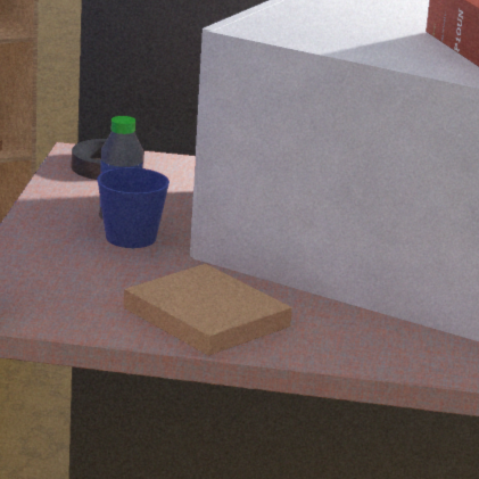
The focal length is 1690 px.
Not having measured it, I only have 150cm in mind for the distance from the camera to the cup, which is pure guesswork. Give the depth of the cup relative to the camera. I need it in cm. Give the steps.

Physical size: about 7.4 cm
Endpoints: (101, 207), (163, 207)
Apparent size = 163 - 101 = 62 px
Depth = focal length * physical size / apparent size = 1690 * 7.4 / 62 = 201.7 cm
